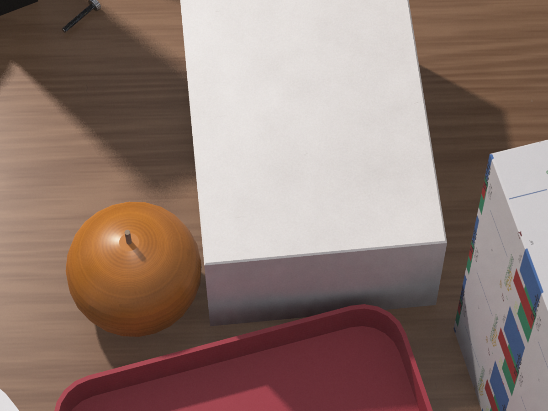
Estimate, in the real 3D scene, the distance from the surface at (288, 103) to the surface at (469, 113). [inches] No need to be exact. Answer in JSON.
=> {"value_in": 5}
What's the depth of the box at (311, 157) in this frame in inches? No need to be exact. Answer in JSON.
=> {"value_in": 33}
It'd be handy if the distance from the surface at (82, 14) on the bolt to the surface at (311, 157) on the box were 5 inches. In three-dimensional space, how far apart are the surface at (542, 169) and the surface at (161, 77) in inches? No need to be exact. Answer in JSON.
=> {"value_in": 11}
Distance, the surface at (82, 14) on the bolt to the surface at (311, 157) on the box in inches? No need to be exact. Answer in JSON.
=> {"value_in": 7}
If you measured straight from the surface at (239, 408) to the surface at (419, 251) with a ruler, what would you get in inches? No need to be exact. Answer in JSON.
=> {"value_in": 4}
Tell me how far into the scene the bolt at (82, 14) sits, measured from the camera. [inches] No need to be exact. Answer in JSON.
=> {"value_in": 37}
